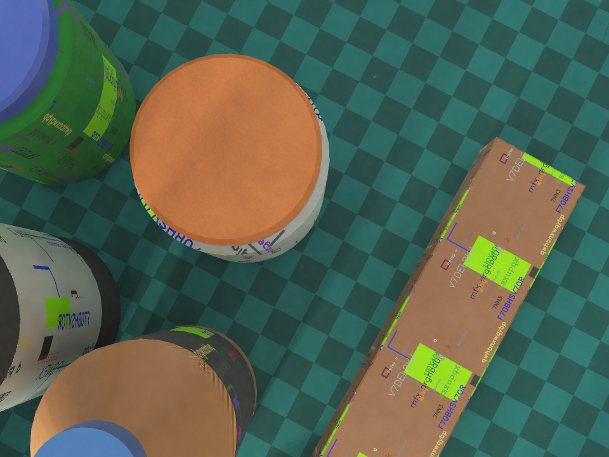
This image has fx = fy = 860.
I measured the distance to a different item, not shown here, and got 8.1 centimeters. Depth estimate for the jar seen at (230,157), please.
31.5 centimeters
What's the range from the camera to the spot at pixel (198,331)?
38.4 centimeters
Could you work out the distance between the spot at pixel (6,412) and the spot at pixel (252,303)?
13.2 centimeters
